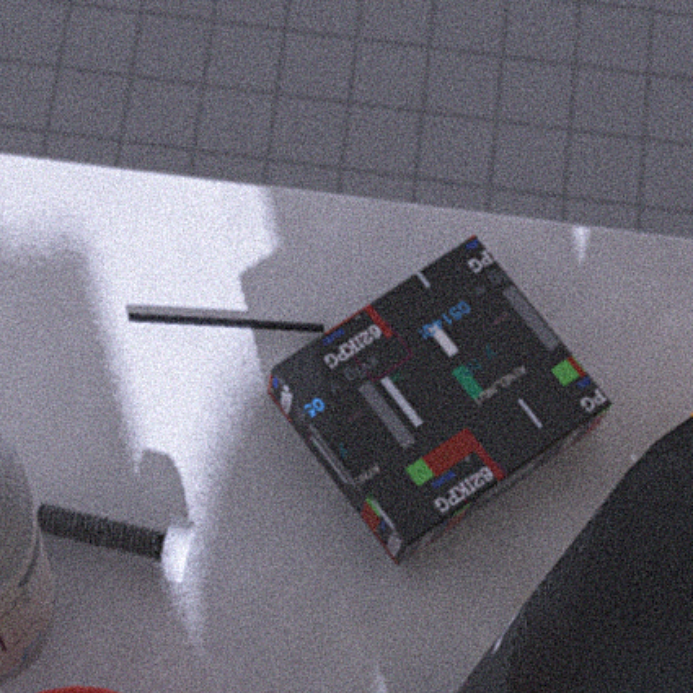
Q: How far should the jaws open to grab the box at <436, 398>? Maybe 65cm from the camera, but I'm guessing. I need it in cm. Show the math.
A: Distance ≈ 57.0 cm
Edge pixels: (326, 472), (543, 321)
Size in the image = √((543 - 326)² + (472 - 321)²) = 264 px
Focal length ≈ 1890 px
True size = distance × size in the image / focal length = 57.0 × 264 / 1890 = 8.0 cm
